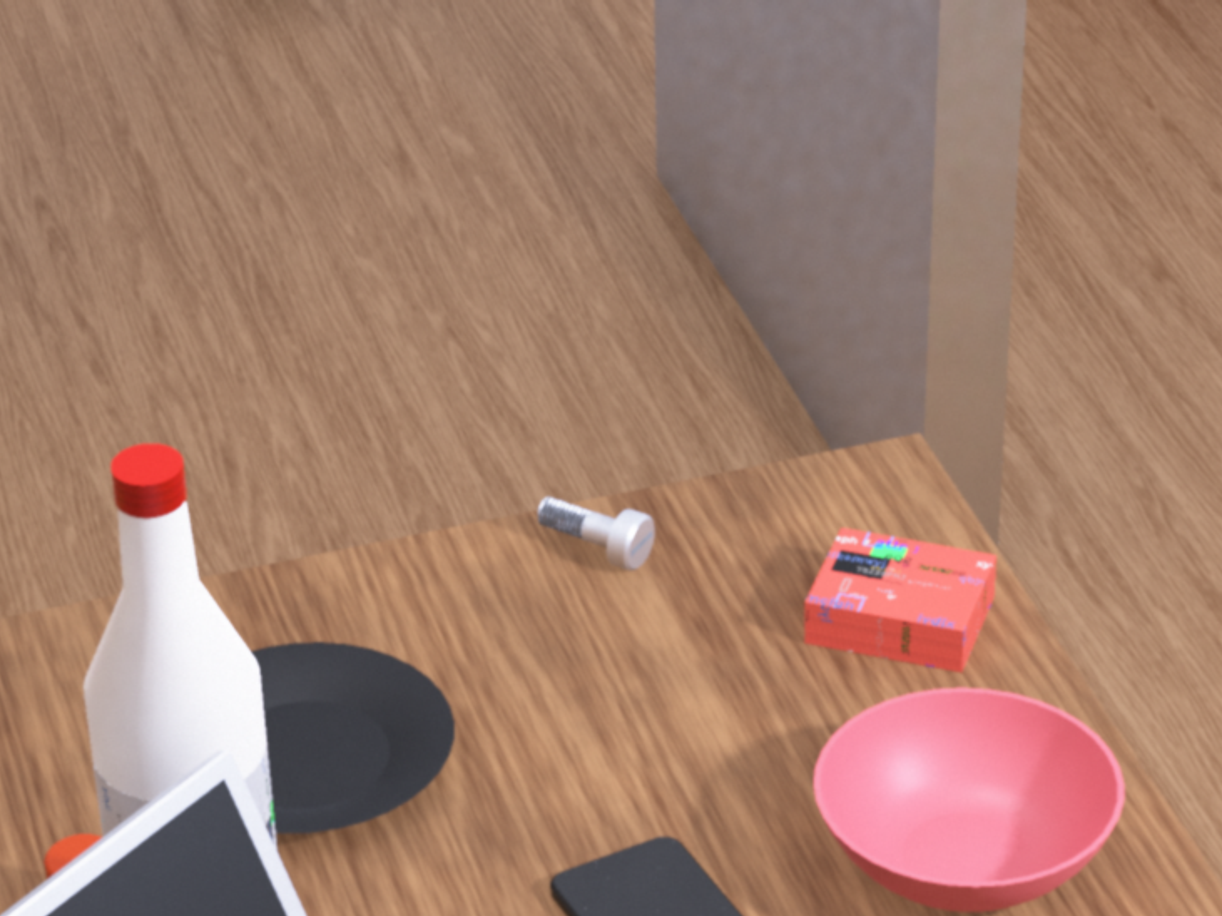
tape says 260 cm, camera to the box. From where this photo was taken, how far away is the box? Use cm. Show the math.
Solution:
Distance from the camera = 260.0 cm (your figure)
No estimate is needed, so the answer is 260.0 cm.
